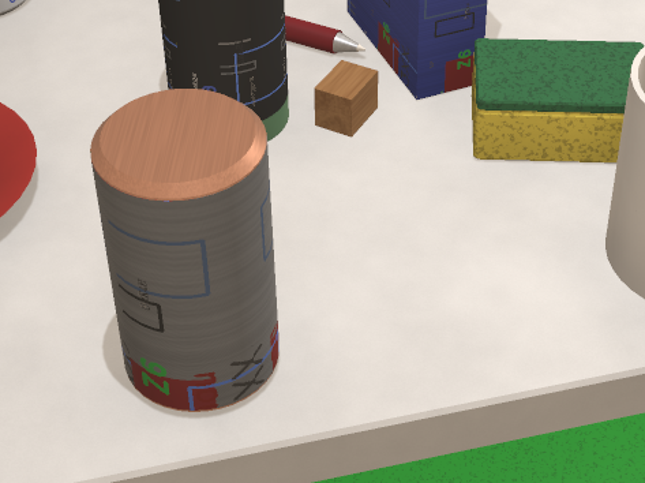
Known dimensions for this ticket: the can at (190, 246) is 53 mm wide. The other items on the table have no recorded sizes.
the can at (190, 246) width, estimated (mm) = 53
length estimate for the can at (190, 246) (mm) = 112
